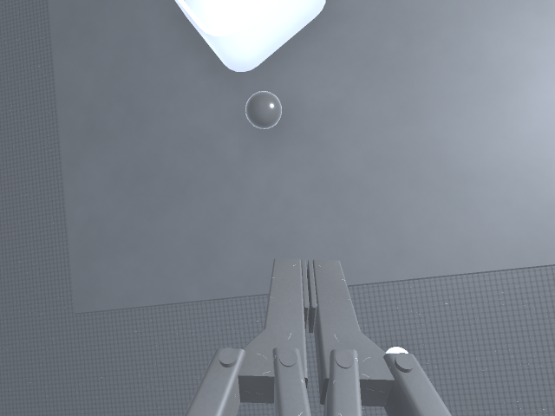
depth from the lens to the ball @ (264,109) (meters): 0.373
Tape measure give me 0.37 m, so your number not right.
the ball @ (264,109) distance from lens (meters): 0.37
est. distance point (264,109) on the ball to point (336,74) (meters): 0.103
